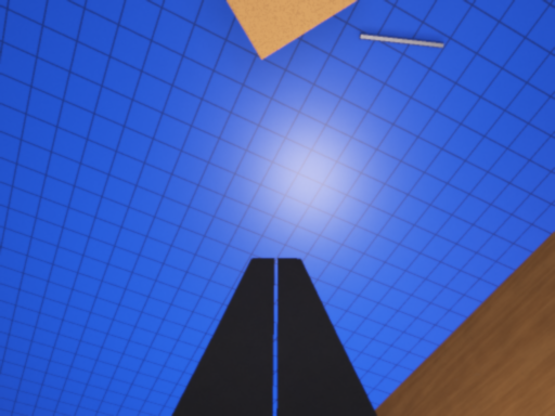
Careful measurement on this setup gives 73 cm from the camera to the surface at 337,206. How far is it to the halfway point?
It works out to 36.5 cm.
